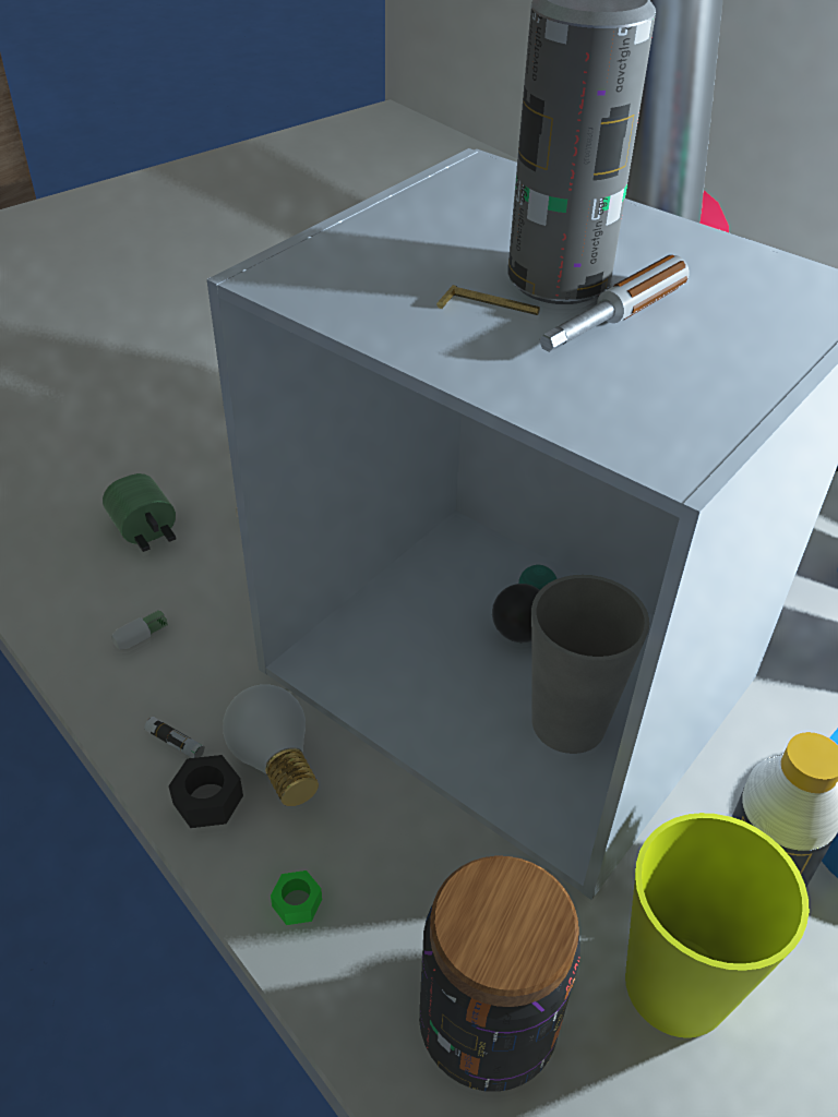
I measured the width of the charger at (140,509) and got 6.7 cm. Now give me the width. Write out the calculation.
Physical size = 6.7 cm (given)
Answer: 6.7 cm
